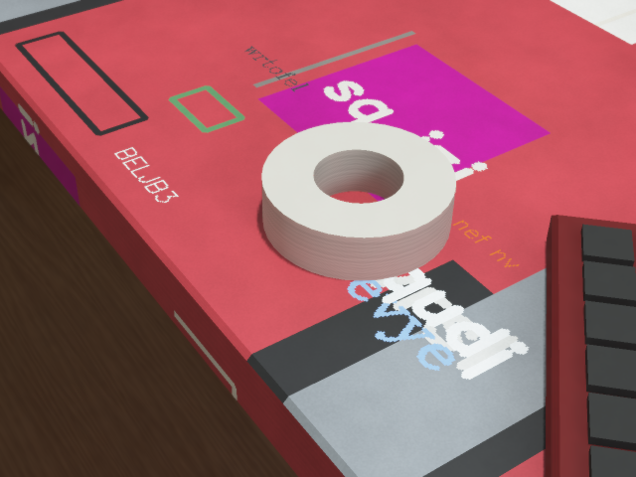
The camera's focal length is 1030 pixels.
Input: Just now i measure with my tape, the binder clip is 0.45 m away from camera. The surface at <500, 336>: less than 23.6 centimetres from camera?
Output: Nope.
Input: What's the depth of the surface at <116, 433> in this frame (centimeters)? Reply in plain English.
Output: Close to 143.7 centimetres.
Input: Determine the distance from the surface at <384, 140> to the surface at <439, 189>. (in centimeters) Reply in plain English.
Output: I'd say 3.4 centimetres.
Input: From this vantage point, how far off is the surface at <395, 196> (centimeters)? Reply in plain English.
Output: Estimated at 35.2 centimetres.
